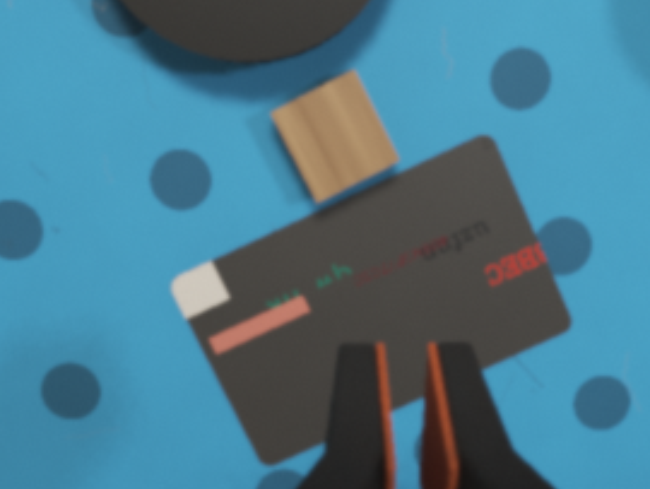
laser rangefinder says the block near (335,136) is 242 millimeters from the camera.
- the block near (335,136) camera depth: 242 millimeters.
